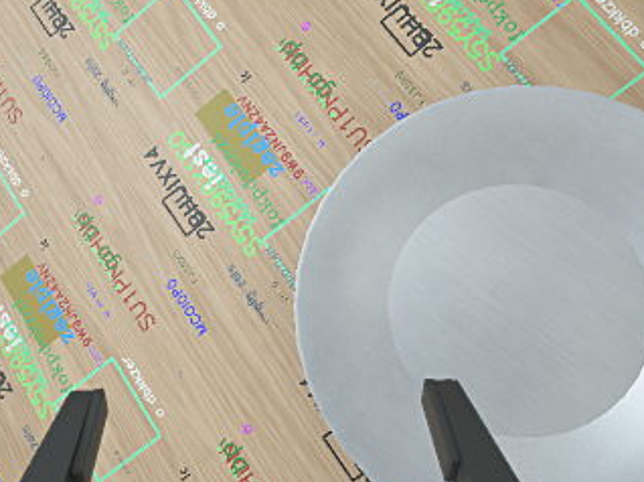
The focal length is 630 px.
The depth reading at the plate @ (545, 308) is 33.6 centimeters.
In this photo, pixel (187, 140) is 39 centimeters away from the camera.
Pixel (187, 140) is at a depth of 39 centimeters.
